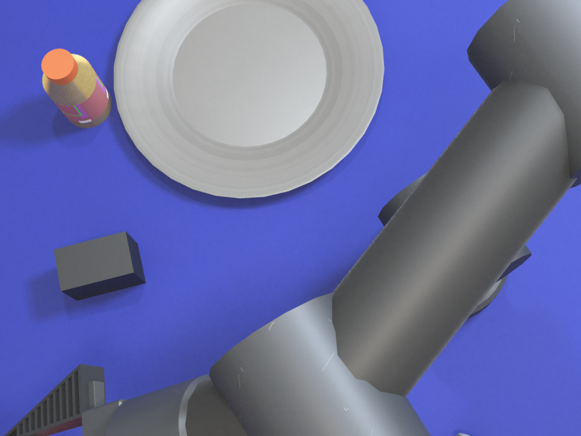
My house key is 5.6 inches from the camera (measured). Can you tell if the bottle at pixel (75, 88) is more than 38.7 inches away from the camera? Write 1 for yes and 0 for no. 0
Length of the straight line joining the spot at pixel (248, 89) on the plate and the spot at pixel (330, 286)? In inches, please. ~8.4 inches
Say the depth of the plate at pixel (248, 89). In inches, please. Roughly 36.3 inches.
